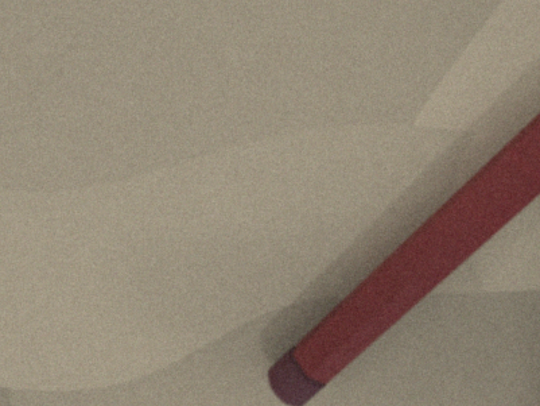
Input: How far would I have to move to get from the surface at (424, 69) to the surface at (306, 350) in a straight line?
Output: 5.7 centimetres
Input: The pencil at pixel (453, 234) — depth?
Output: 11.6 centimetres
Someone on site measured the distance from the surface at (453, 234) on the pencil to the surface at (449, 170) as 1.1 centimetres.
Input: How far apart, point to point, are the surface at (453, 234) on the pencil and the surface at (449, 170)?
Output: 1.1 centimetres
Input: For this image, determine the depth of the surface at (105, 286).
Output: 11.8 centimetres
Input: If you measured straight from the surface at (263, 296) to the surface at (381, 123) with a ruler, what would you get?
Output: 4 centimetres
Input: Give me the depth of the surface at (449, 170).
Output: 11.8 centimetres
